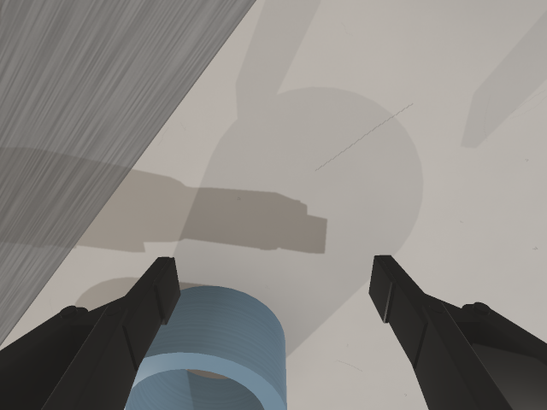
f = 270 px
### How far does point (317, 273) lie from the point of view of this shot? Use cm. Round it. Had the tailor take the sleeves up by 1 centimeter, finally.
around 16 centimeters

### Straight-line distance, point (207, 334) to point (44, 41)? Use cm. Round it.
around 16 centimeters

